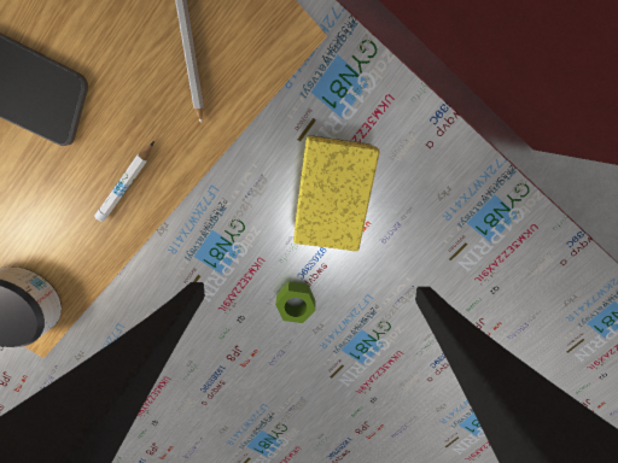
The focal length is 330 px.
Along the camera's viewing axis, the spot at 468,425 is 0.448 m out.
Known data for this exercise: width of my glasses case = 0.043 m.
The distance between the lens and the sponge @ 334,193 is 0.297 m.
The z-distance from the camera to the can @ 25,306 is 0.335 m.
